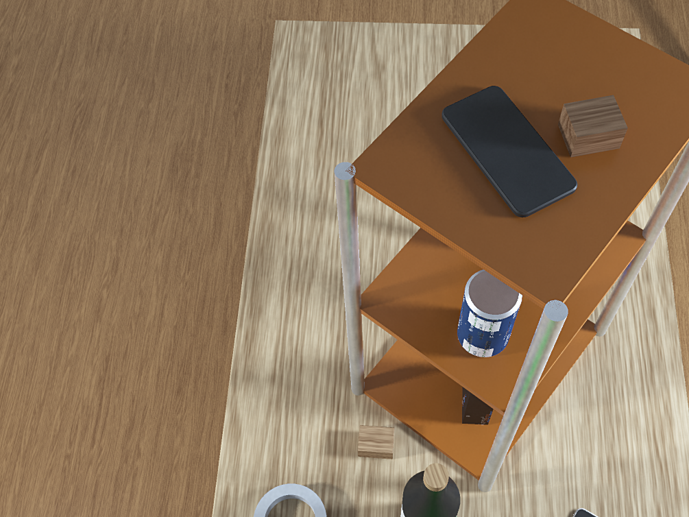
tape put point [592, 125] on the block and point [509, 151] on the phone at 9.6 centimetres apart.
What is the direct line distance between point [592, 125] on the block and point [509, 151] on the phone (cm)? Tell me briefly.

No need to estimate: it's 9.6 centimetres.

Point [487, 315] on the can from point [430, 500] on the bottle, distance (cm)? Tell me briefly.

Straight line: 30.4 centimetres.

